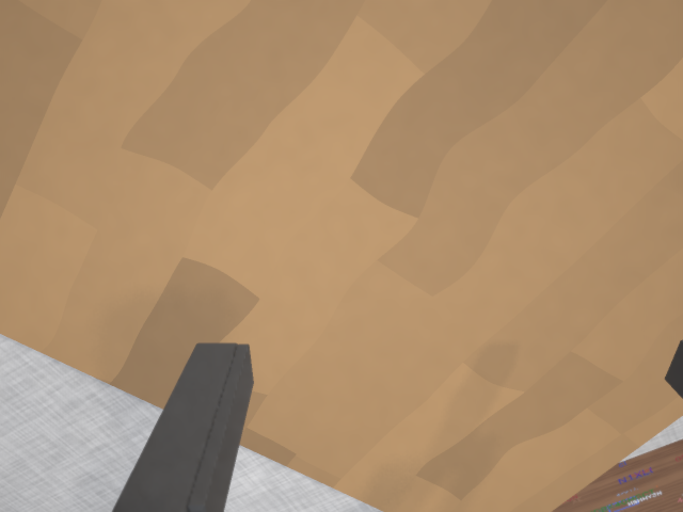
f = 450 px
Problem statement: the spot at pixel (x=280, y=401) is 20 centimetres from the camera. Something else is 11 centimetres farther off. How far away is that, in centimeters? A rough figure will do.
31 centimetres
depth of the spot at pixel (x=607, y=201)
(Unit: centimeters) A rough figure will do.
16 centimetres
